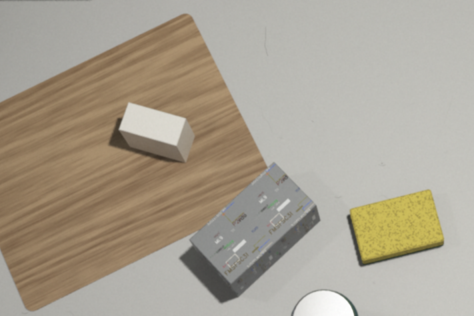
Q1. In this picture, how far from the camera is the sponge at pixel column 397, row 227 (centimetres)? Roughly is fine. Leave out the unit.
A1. 174

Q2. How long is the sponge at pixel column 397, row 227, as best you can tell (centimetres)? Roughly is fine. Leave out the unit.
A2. 10

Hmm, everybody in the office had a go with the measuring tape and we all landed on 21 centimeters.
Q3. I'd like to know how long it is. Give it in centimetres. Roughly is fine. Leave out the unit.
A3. 21

